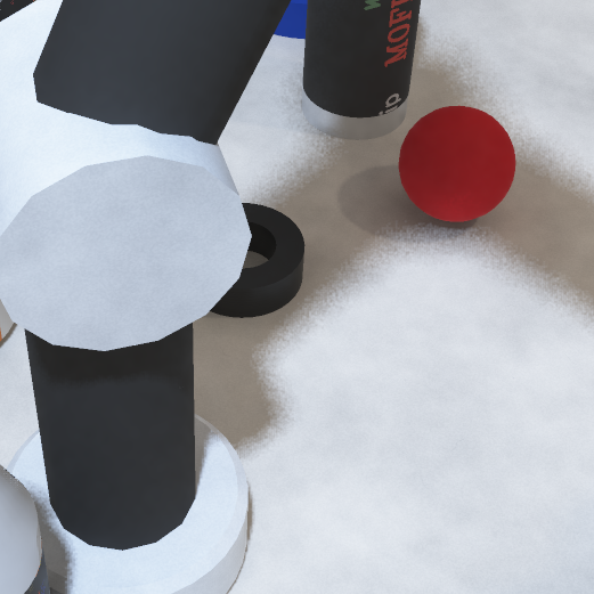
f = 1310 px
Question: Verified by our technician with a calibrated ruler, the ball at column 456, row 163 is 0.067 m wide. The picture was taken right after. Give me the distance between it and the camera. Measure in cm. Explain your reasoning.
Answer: Physical size ≈ 6.7 cm (from the question)
Opposite edges: (399, 164), (514, 164)
Size in the image = 514 - 399 = 115 px
Distance = focal length × physical size / size in the image = 1310 × 6.7 / 115 = 76.3 cm
